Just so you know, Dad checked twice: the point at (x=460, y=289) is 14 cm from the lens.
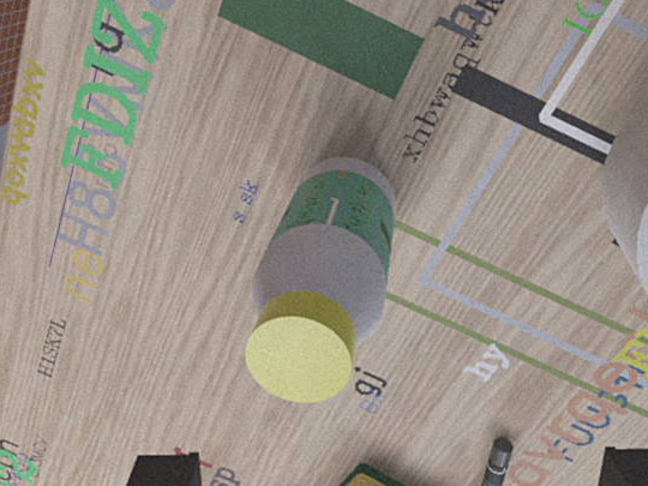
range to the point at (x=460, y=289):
14 cm
